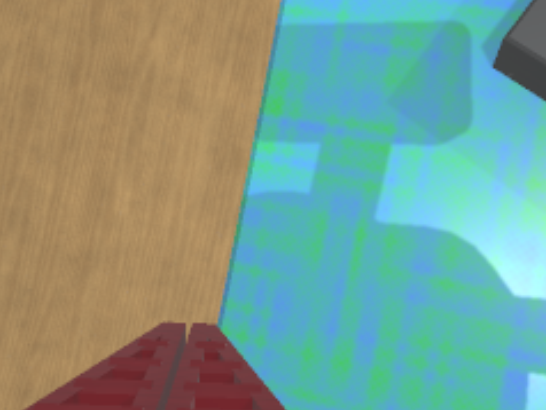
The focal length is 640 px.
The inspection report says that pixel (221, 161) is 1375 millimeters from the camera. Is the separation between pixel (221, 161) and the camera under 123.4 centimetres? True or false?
false

